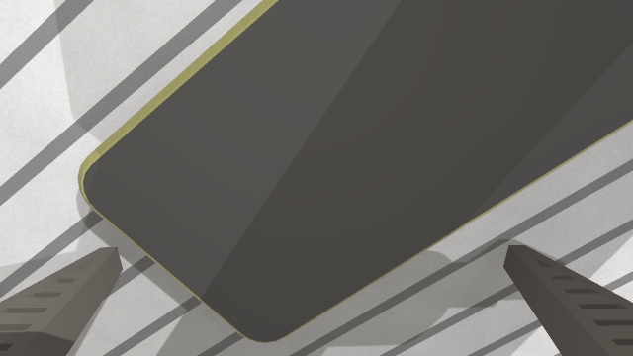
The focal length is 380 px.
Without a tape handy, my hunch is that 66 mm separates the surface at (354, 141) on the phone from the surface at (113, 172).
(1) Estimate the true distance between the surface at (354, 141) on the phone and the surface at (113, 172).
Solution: 55 mm
